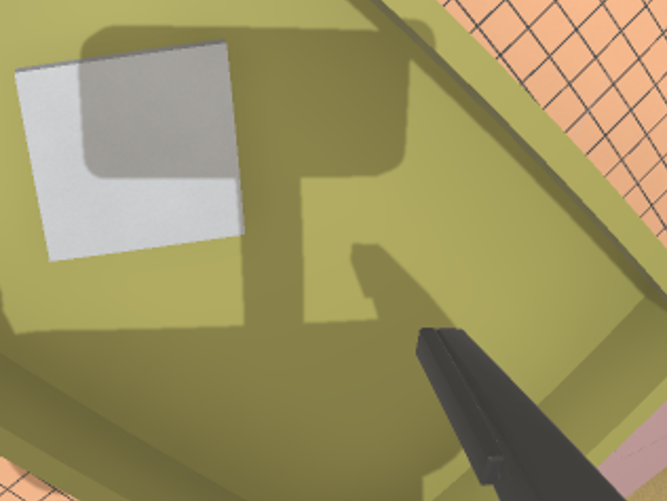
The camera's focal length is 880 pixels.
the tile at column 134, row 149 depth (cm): 19.9
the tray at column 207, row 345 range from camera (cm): 23.4
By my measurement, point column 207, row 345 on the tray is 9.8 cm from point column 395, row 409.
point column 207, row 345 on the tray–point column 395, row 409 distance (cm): 9.8
